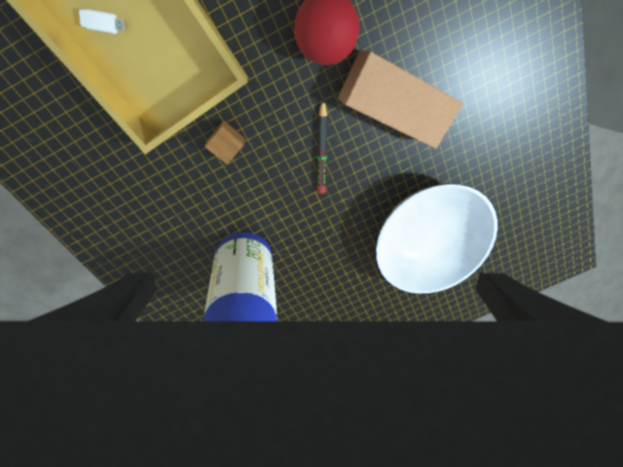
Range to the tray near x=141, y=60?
332 millimeters.
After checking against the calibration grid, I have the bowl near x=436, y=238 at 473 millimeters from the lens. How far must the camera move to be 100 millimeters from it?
373 millimeters.
